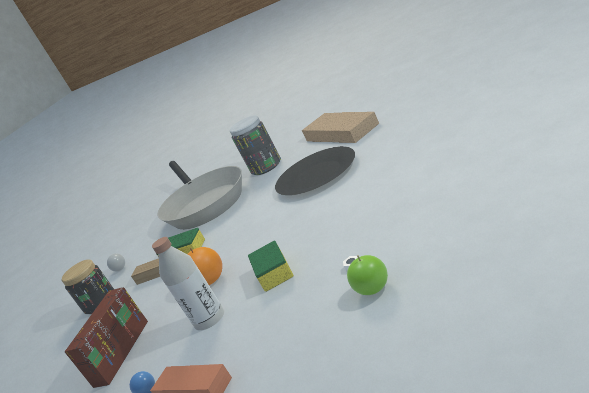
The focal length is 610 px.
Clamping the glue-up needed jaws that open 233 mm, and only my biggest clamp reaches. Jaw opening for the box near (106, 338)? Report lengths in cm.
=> 9.6 centimeters
